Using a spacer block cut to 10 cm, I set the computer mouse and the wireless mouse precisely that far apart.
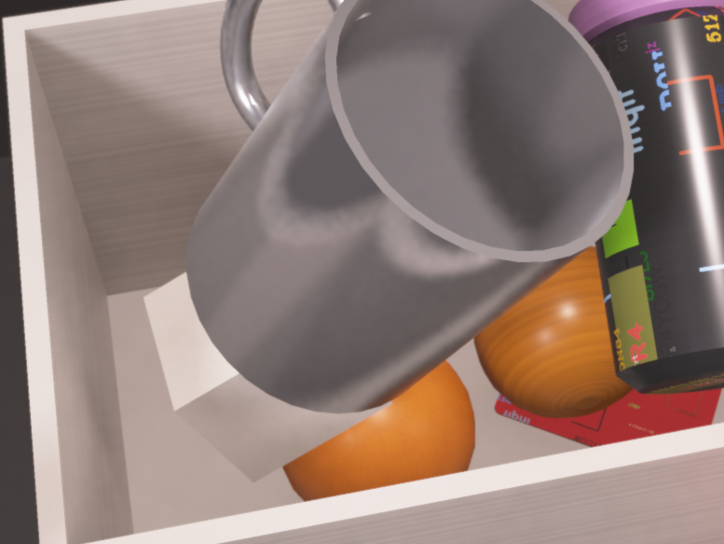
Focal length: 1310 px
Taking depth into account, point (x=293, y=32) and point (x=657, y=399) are 22 cm apart.
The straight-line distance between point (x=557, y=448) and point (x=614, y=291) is 16 cm.
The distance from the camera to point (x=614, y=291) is 40 cm.
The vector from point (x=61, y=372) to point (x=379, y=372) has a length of 9 cm.
